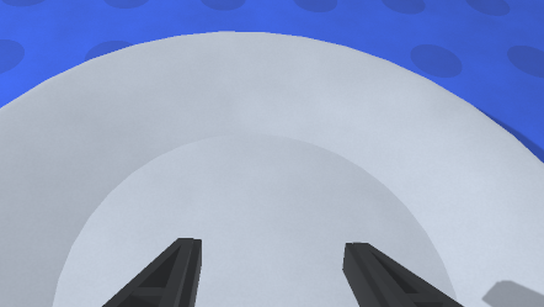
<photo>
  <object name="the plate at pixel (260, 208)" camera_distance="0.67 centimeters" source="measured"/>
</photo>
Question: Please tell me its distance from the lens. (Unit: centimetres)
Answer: 0.67 centimeters can't be right. It looks like about 14.3 centimeters.

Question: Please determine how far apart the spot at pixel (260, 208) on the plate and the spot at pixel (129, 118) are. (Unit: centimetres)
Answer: 6.5 centimeters

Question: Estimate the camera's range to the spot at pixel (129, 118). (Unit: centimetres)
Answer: 15.3 centimeters

